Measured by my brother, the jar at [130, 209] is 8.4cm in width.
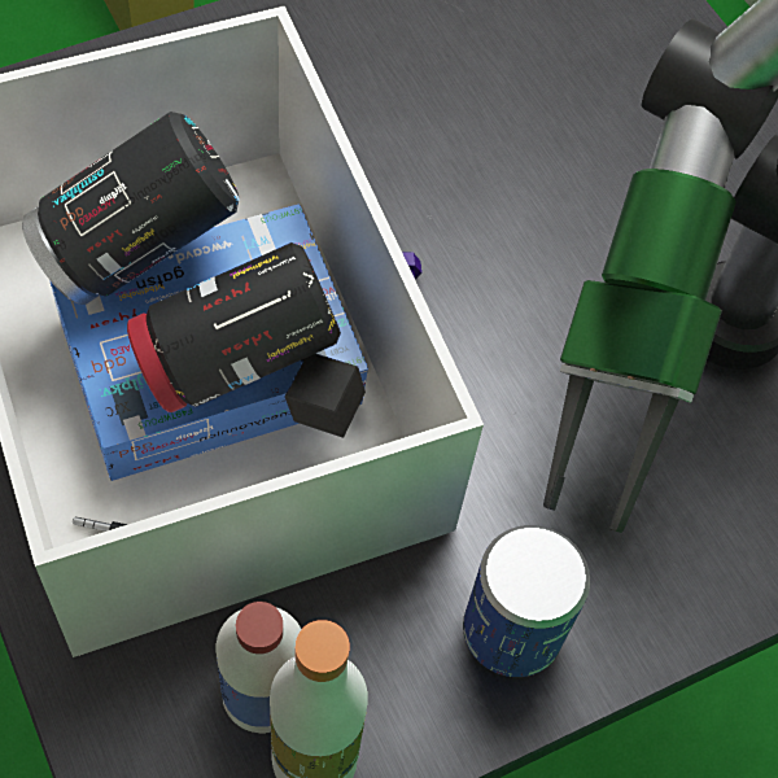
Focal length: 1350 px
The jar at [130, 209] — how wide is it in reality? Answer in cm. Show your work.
Real span = 8.4 cm (your figure)
So the width is 8.4 cm.
